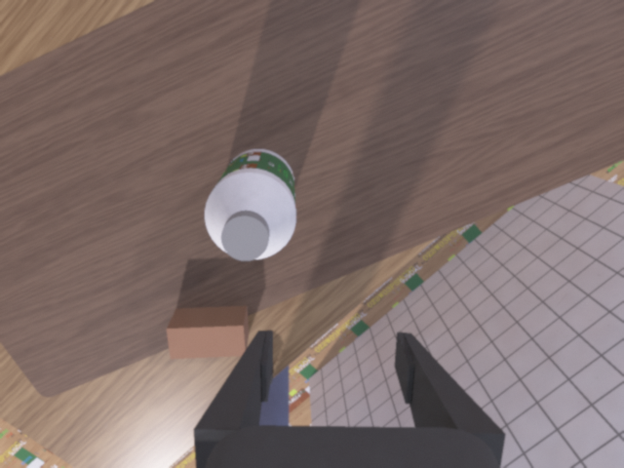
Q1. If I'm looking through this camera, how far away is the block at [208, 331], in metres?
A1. Roughly 0.453m

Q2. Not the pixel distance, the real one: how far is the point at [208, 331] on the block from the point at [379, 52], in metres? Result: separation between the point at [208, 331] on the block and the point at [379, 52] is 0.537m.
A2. 0.537m

